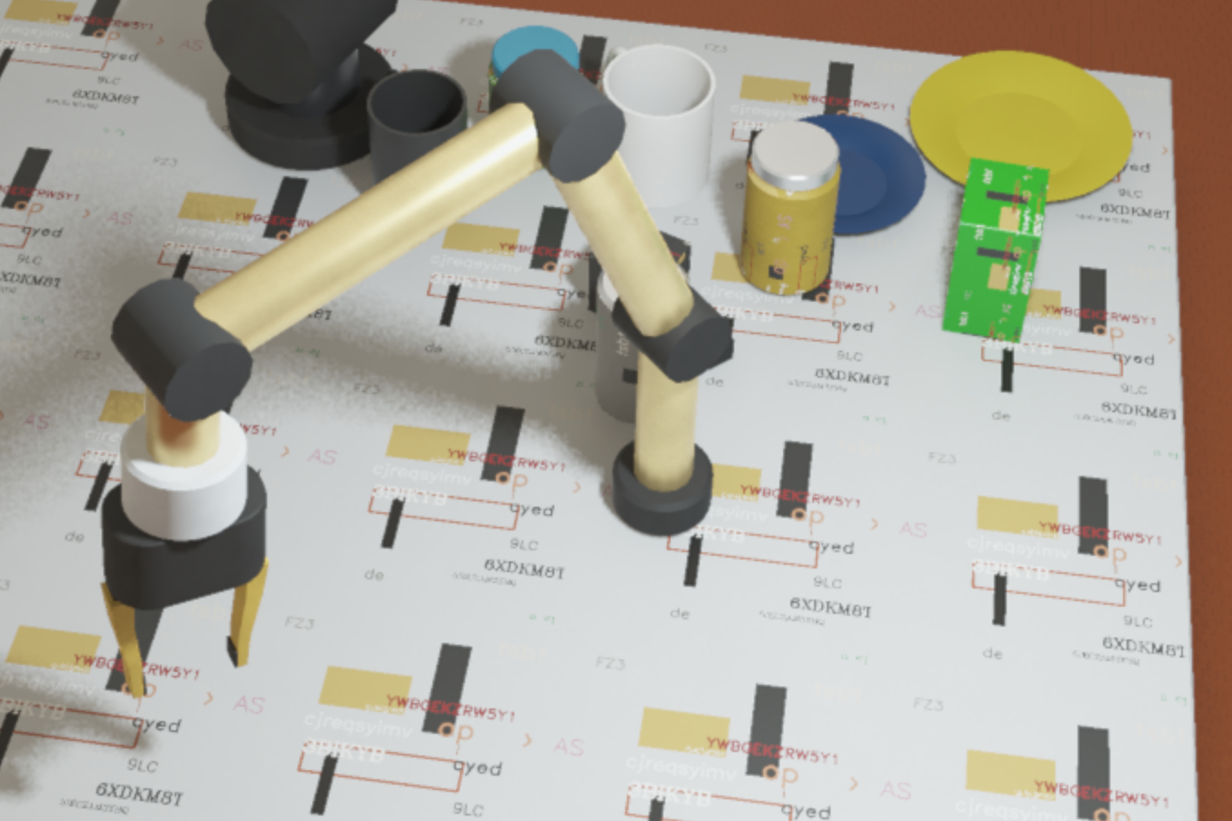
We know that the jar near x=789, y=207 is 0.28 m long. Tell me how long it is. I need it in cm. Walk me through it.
True size ≈ 28.0 cm (from the question)
So the length is 28.0 cm.
